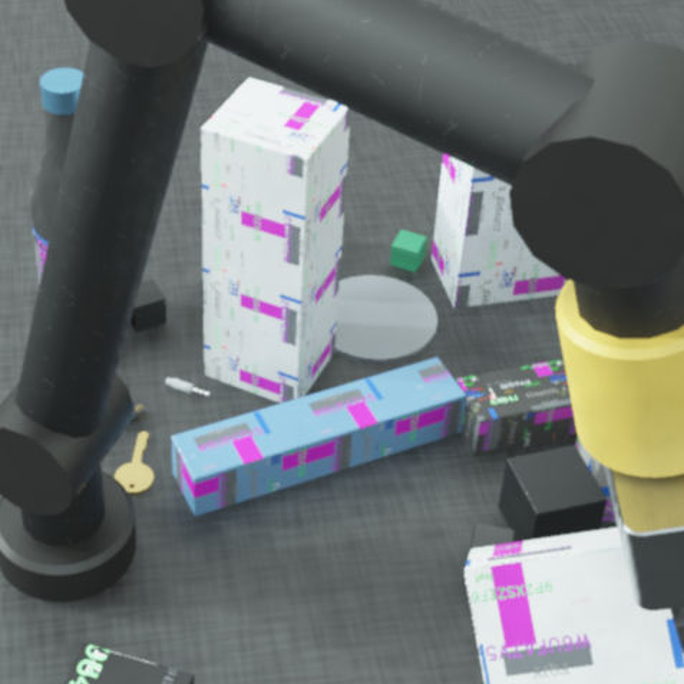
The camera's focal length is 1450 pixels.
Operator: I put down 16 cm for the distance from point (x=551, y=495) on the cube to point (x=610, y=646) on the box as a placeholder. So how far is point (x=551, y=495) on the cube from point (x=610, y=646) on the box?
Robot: 22 cm
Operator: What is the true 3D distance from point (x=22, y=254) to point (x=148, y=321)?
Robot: 14 cm
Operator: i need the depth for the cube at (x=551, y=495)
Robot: 94 cm
